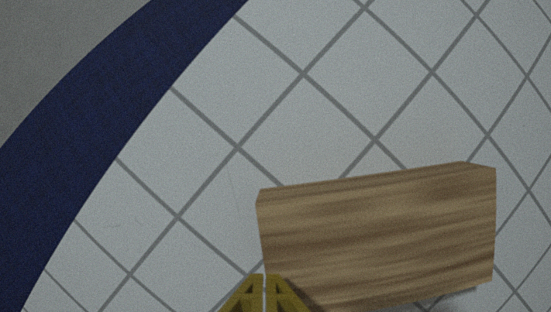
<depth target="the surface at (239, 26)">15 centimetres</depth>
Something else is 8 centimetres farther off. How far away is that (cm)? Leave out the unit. 23
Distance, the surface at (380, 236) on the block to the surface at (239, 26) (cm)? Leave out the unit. 11
